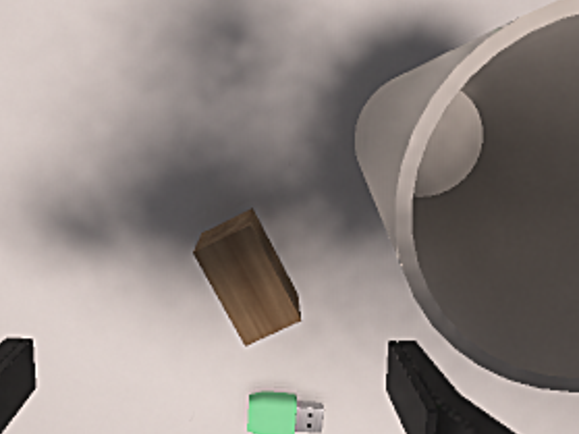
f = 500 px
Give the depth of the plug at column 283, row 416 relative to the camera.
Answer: 21.9 centimeters
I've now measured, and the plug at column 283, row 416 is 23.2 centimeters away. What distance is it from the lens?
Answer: 23.2 centimeters
